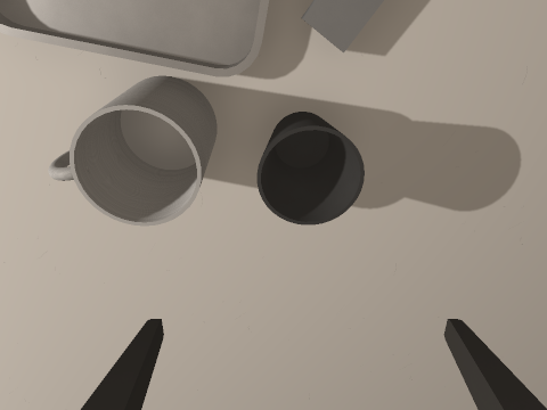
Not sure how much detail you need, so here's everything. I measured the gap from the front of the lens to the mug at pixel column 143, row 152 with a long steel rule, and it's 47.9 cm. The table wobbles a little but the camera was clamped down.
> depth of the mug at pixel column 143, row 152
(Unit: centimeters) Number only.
47.9
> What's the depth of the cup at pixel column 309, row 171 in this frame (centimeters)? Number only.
48.3
